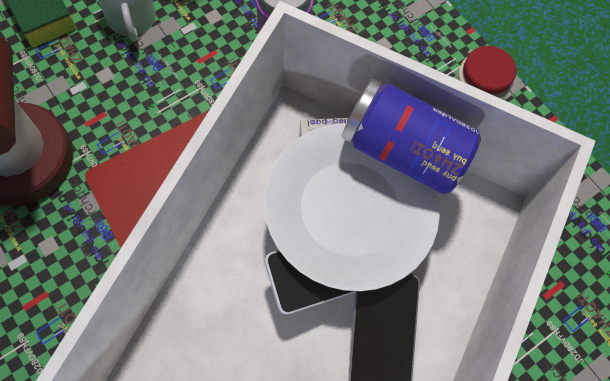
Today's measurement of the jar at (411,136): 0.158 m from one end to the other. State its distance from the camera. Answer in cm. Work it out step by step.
Actual size ≈ 15.8 cm (your figure)
Edges: (354, 107), (468, 166)
Apparent size = √((468 − 354)² + (166 − 107)²) = 128 px
Focal length ≈ 630 px
Distance from the camera = focal length × actual size ÷ apparent size = 630 × 15.8 ÷ 128 = 77.8 cm
